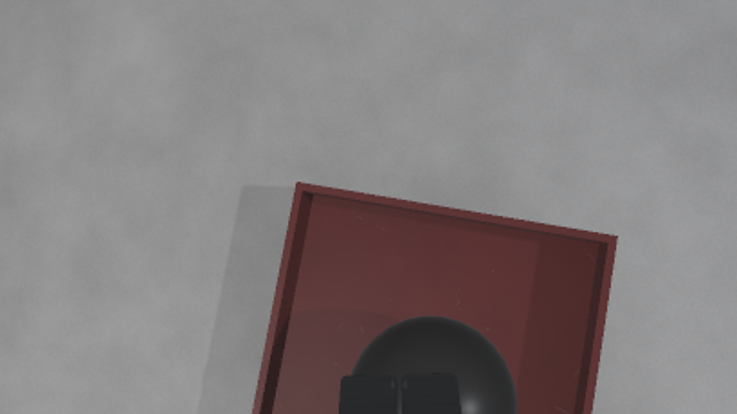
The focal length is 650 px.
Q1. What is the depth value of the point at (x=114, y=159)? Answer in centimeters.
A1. 28.1 cm.

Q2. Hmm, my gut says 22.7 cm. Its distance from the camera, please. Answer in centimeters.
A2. 28.1 cm.

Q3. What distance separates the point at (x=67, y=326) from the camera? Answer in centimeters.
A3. 27.9 cm.

